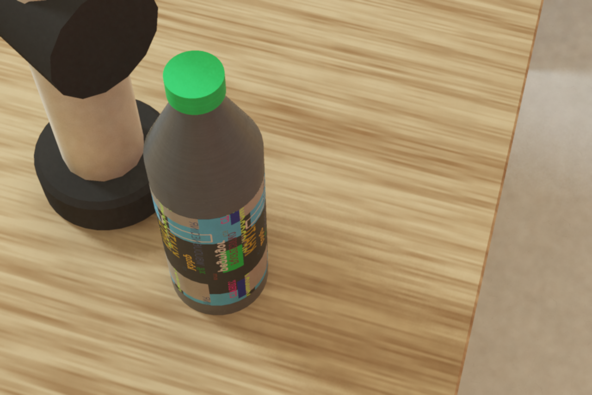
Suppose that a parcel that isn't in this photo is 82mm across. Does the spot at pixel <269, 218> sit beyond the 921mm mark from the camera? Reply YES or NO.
NO
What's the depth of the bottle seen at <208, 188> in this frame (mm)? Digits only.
480
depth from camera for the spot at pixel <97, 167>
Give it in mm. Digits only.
605
